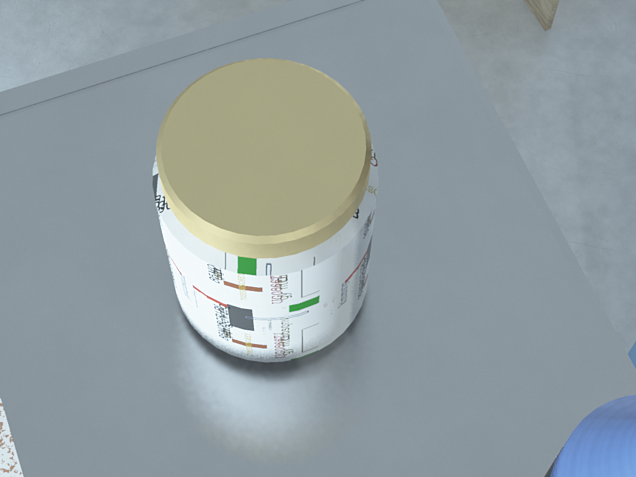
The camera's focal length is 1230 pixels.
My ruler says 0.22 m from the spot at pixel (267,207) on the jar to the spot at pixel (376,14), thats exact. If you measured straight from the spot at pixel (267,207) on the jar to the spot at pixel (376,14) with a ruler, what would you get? 0.22 m
